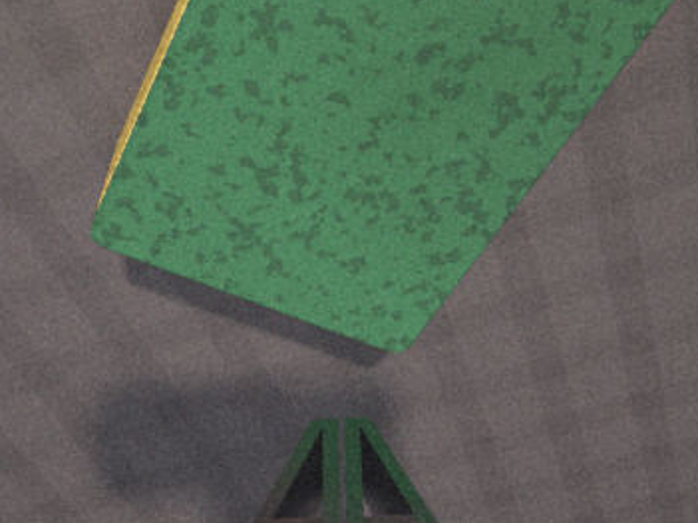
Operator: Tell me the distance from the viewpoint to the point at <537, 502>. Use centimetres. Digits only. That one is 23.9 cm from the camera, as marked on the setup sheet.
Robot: 23.9
